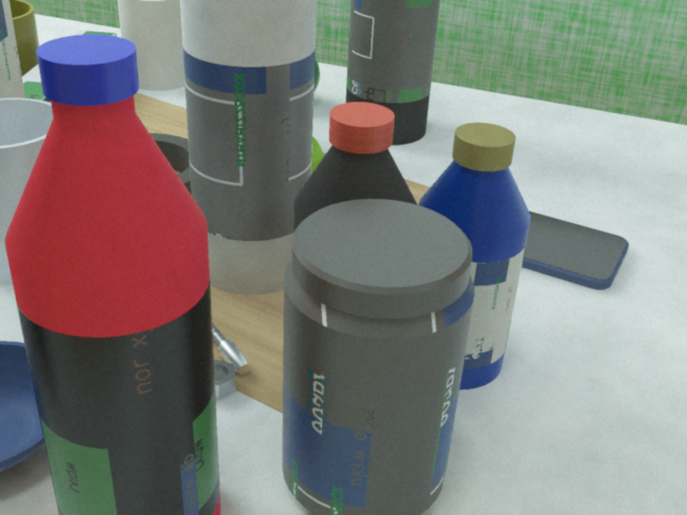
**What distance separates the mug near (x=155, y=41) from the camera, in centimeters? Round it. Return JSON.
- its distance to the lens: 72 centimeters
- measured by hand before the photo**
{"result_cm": 72}

